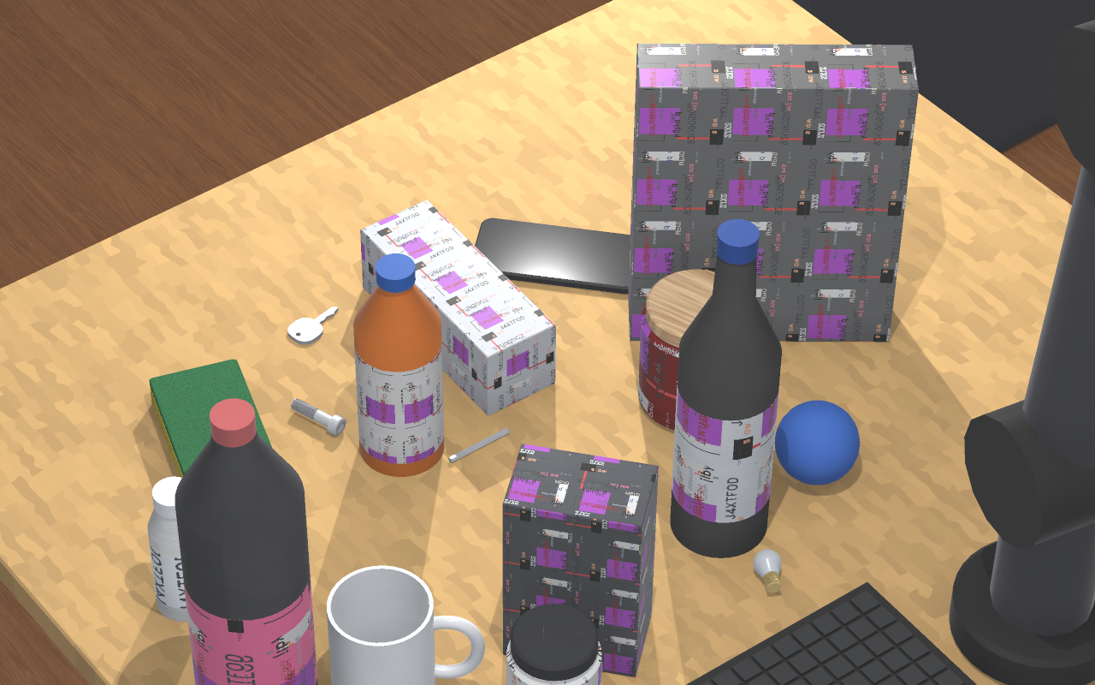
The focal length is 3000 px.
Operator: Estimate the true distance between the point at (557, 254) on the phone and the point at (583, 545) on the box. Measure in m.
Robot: About 0.47 m.
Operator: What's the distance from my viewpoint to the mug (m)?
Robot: Roughly 2.22 m from the viewpoint.
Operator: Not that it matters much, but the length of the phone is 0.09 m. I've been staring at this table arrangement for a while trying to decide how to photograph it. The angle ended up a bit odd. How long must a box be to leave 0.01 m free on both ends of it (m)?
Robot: It works out to 0.11 m.
